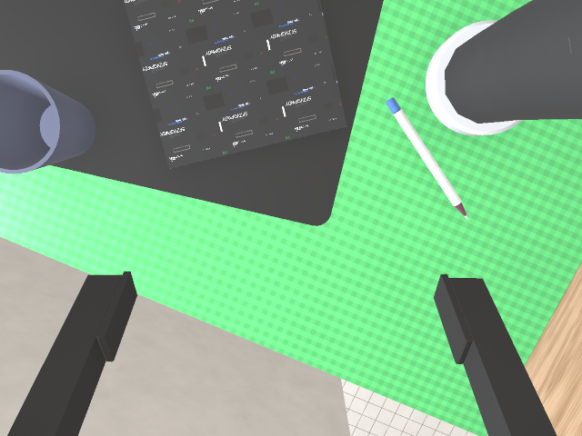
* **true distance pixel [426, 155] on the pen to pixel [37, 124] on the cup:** 336 millimeters
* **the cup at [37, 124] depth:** 388 millimeters
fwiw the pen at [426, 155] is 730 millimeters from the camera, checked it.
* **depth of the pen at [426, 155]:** 730 millimeters
